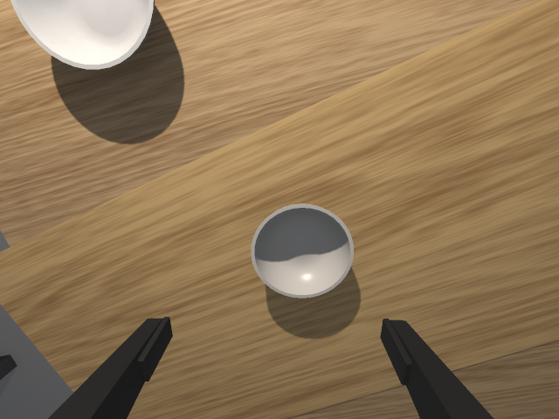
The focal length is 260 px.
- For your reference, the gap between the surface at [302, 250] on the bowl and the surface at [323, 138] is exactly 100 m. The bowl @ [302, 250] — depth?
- 241 mm
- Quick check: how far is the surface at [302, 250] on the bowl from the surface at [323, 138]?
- That 100 m doesn't fit this picture. I'd estimate 103 mm.
